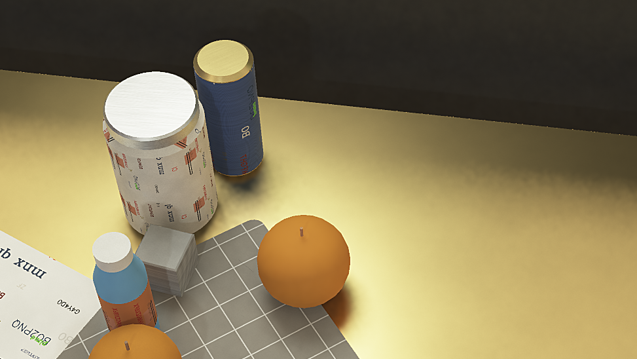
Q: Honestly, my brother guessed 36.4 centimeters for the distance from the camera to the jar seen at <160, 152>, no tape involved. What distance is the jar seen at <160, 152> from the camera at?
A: roughly 96.6 centimeters
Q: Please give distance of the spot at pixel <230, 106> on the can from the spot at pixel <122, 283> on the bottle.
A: roughly 19.8 centimeters
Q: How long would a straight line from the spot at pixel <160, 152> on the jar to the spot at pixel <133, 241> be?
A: roughly 12.8 centimeters
